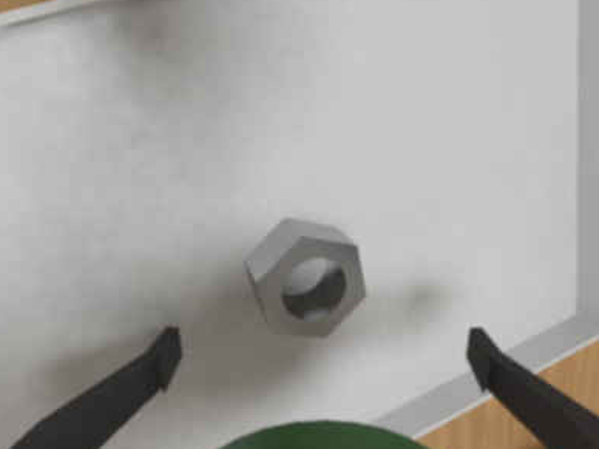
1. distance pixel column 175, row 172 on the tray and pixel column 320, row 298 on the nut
7.2 cm.
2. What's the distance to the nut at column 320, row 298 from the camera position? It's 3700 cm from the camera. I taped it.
Roughly 18.6 cm. The 3700 cm figure must have the wrong number or unit.
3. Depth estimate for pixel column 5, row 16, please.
11.9 cm.
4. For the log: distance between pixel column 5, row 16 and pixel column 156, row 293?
9.4 cm.
